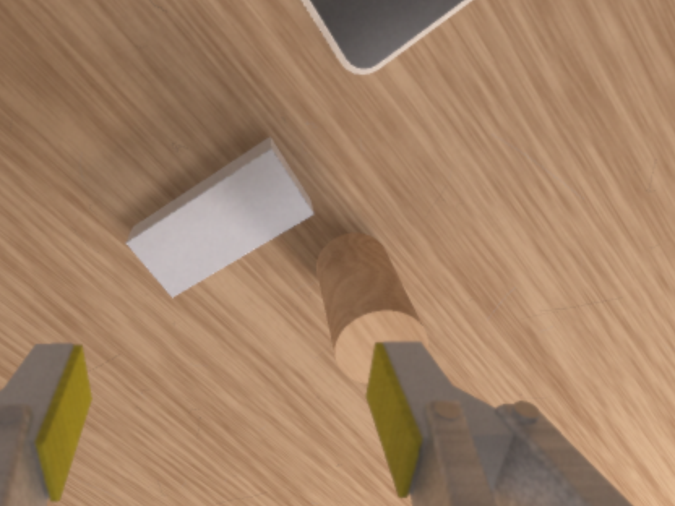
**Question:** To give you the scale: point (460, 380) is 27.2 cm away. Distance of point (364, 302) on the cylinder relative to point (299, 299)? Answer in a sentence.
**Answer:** It comes to 6.4 cm.

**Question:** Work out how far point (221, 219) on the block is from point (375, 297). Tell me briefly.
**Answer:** 6.5 cm

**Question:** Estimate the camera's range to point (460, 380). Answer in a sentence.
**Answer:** The stated value is 27.2 cm.

